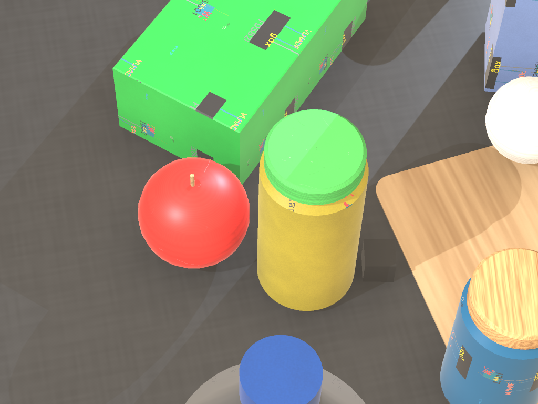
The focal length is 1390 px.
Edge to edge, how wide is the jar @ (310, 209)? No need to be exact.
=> About 6 centimeters.
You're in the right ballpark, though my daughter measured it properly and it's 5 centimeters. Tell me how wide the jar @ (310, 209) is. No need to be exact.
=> 5 centimeters.
